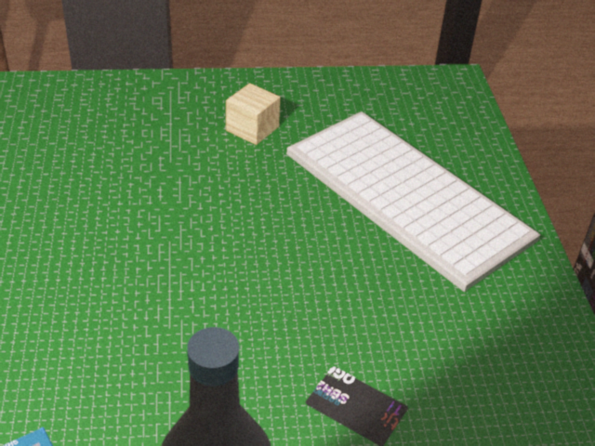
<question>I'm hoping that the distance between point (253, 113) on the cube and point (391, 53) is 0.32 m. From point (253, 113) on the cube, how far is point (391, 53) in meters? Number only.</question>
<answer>1.837</answer>
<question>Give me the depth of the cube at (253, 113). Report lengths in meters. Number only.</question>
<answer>1.104</answer>
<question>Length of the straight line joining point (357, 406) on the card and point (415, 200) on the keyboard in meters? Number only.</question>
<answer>0.297</answer>
